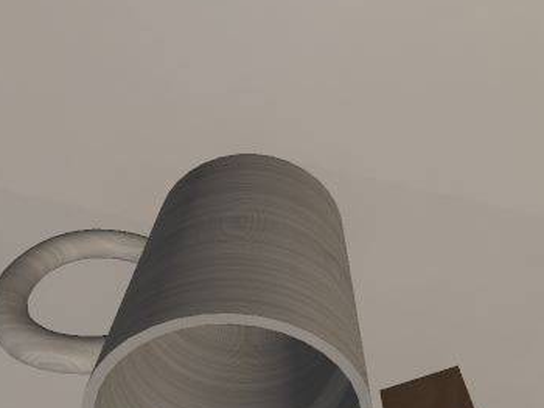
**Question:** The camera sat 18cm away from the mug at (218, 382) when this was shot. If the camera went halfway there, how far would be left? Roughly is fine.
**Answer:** 9cm

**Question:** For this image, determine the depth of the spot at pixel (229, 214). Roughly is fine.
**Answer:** 15cm

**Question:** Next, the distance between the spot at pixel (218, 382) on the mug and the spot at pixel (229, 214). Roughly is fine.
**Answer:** 6cm

